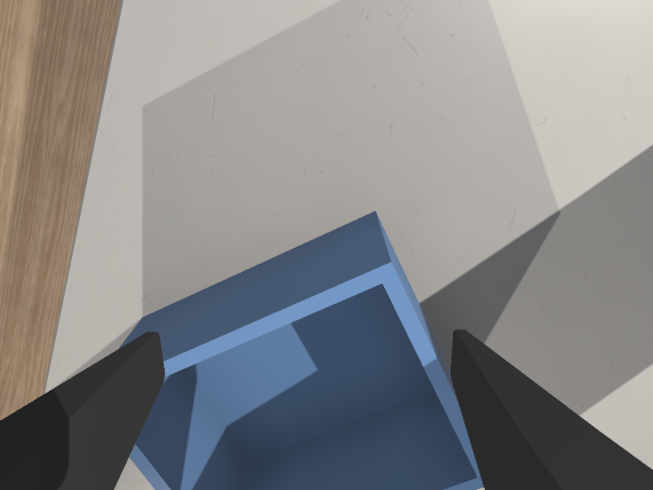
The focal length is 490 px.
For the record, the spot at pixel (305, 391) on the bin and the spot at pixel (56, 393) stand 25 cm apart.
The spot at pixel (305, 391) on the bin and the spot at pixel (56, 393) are 25 cm apart.
